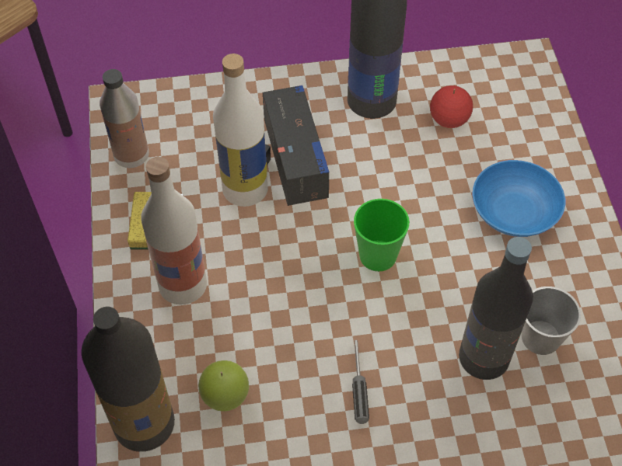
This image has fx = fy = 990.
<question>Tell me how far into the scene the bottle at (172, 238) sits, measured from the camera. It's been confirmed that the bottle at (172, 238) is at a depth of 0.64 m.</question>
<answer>0.64 m</answer>
